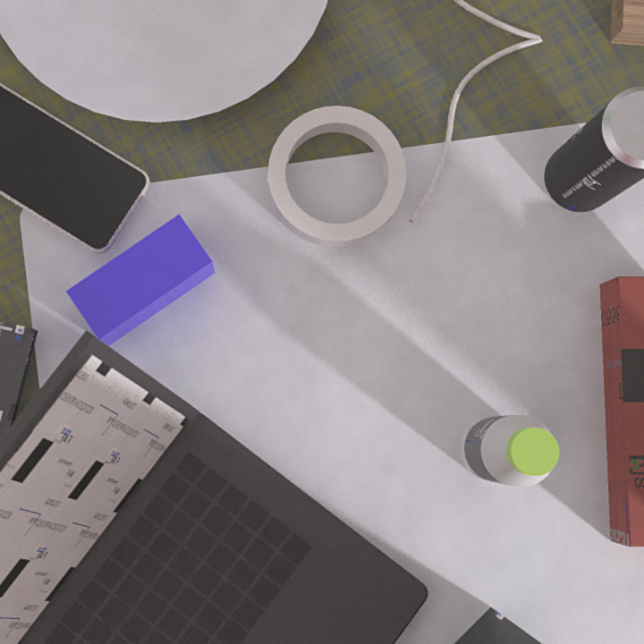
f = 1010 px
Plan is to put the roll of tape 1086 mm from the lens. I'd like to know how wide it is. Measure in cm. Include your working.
Distance: about 73.9 cm
Edge pixels: (267, 176), (405, 176)
Apparent span = 405 - 267 = 138 px
True span = distance * apparent span / focal length = 73.9 * 138 / 1010 = 10.1 cm
